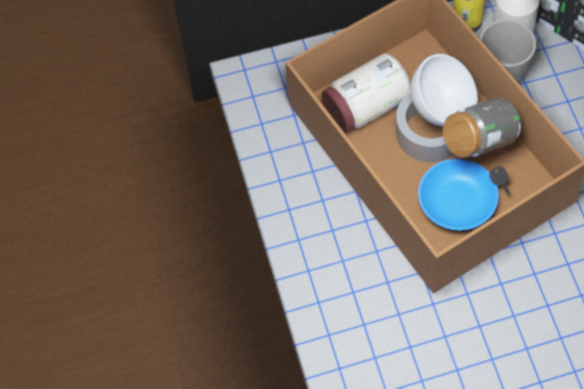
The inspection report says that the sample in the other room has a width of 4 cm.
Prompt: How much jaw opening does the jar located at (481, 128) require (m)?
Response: Something like 0.07 m.

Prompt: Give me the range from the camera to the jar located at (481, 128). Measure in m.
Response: The depth is 1.96 m.

